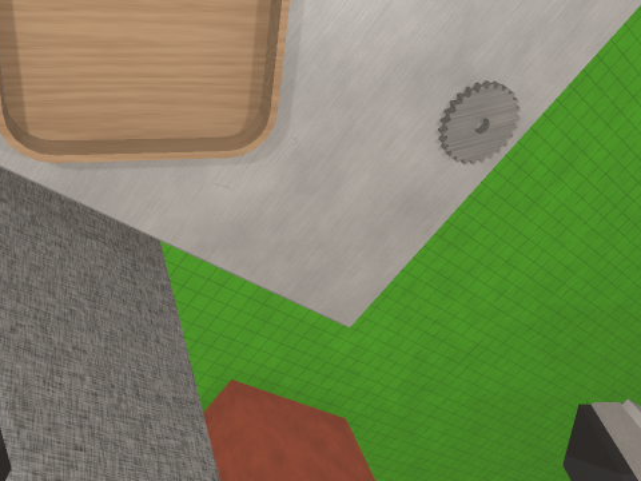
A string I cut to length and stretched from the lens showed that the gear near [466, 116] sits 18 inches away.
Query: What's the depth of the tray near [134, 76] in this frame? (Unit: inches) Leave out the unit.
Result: 14.4
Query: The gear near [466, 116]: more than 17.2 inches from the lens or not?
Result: Yes.
